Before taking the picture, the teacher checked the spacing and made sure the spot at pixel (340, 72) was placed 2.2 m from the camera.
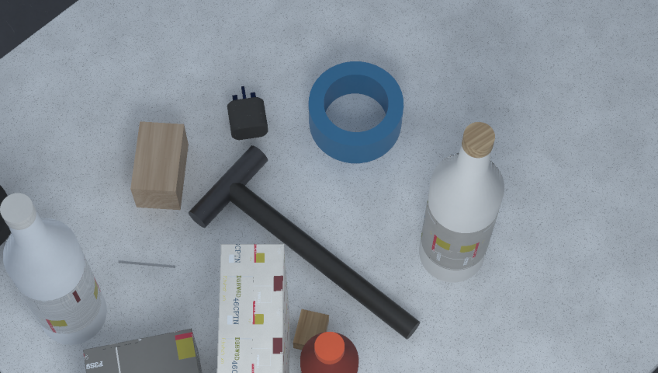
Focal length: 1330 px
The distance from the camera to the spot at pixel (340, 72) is 2.2 m.
